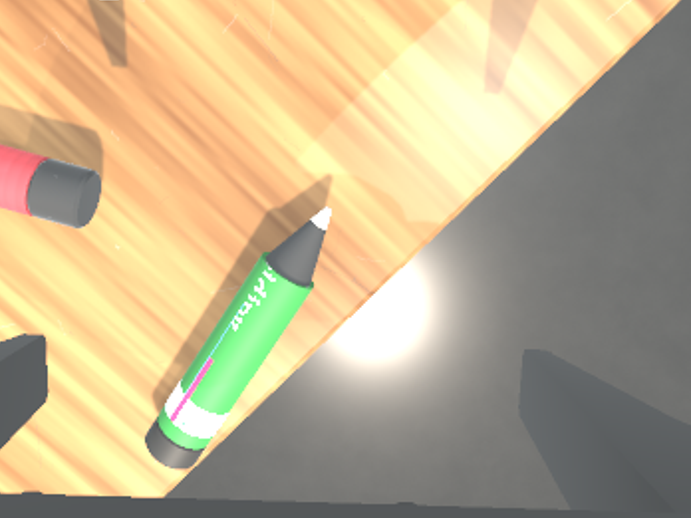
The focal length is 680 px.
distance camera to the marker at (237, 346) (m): 0.196
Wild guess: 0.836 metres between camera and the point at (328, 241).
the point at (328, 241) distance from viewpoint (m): 0.206
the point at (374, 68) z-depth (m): 0.192
